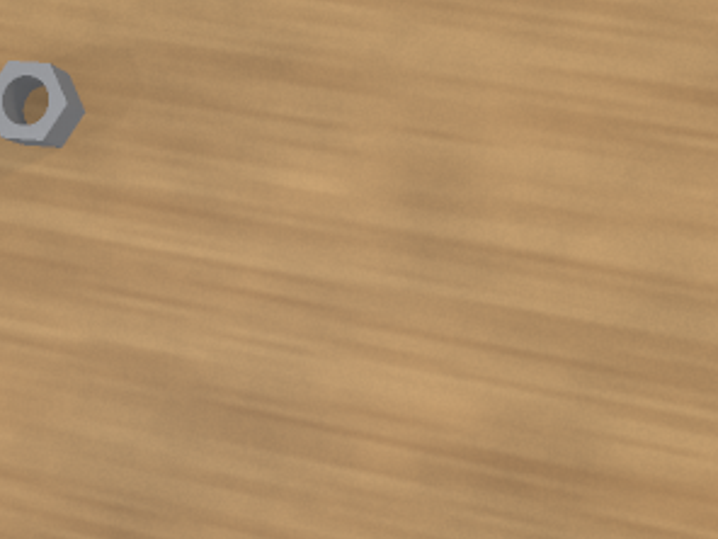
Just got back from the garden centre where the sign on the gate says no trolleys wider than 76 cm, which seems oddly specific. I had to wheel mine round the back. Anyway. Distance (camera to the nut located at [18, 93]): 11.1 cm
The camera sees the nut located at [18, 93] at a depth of 11.1 cm.
